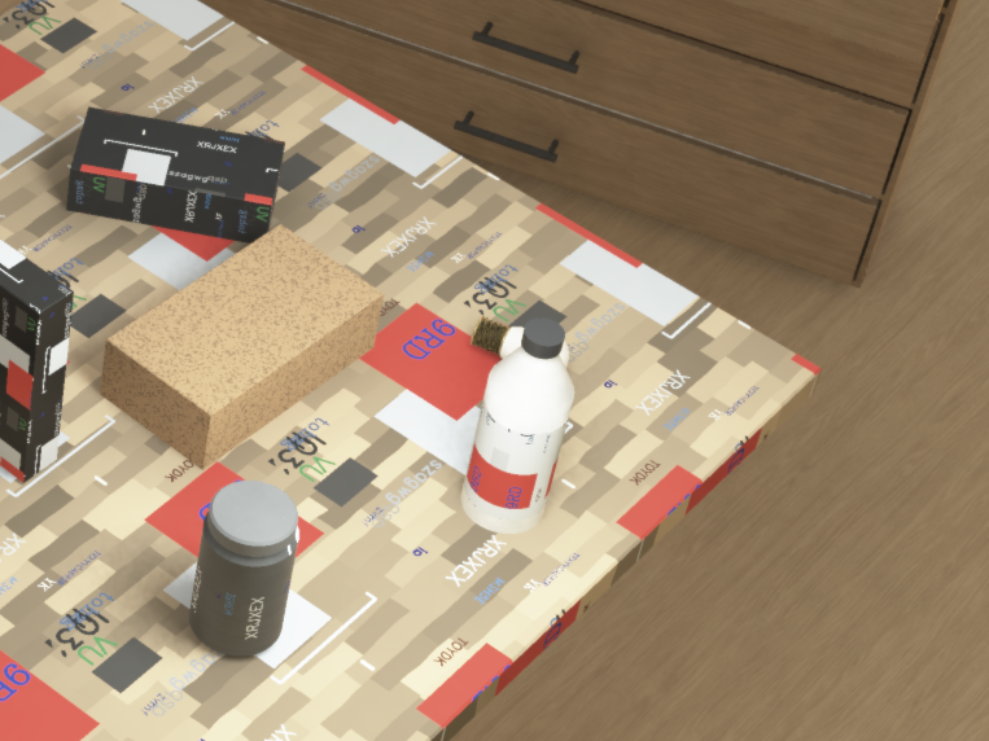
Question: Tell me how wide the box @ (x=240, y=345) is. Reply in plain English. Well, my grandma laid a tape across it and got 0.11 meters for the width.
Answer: According to the information above, 0.11 meters.

